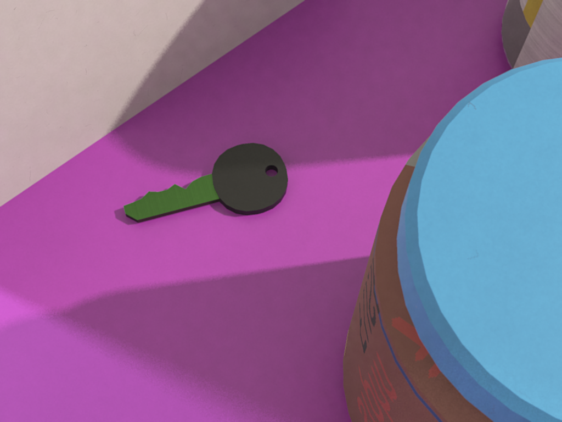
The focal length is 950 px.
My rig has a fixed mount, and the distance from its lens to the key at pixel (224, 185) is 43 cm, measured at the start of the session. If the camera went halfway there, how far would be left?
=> 21.5 cm.
